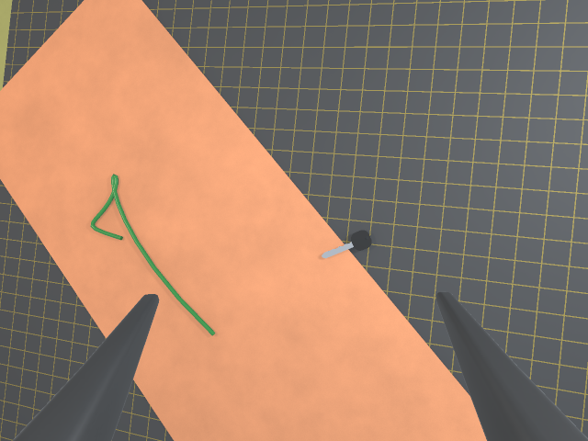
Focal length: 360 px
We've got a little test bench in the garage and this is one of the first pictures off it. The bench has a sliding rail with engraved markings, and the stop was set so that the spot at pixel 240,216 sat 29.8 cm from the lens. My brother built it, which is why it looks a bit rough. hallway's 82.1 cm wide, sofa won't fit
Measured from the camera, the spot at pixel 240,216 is 29.8 cm away.
